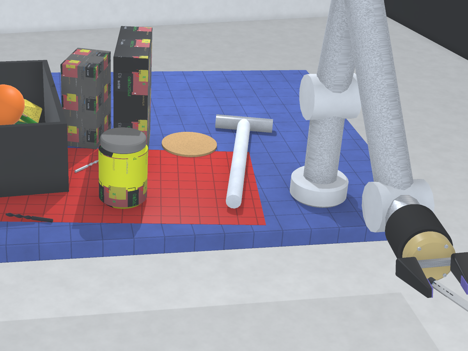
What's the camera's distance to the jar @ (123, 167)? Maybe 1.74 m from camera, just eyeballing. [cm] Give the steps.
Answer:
True span ~ 12.7 cm
Edge pixels: (123, 127), (123, 208)
Span in the image = 208 - 127 = 81 px
Focal length ~ 820 px
Depth = focal length * true span / span in the image = 820 * 12.7 / 81 = 128.6 cm
